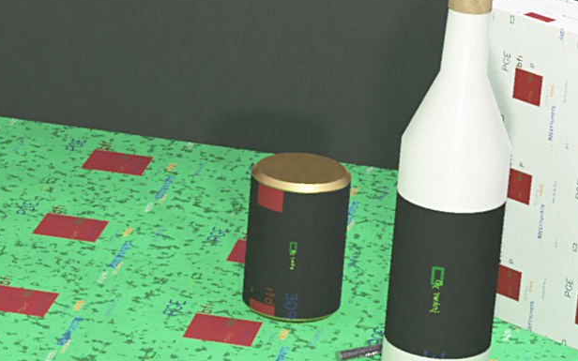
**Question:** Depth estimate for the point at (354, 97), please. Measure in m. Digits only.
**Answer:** 2.63

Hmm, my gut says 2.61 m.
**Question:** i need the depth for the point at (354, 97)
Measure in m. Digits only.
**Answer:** 2.63

